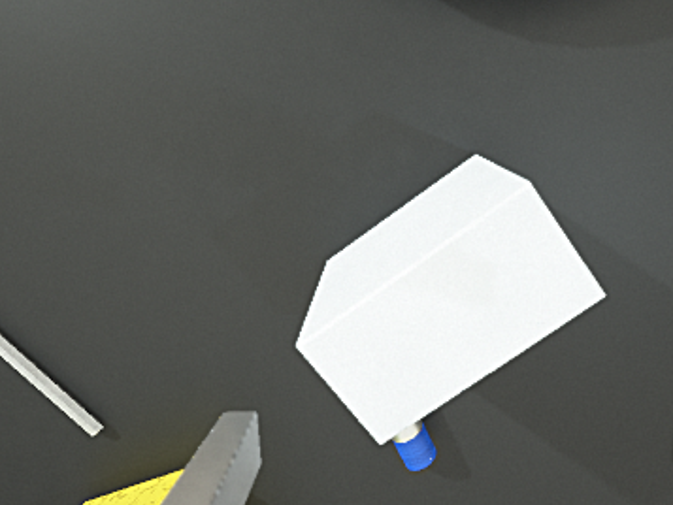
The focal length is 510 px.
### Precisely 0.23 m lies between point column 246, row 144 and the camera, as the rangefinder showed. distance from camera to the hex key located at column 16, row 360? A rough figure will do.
~0.26 m

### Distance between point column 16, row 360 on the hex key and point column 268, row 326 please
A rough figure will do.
~0.12 m

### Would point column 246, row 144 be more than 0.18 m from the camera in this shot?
Yes

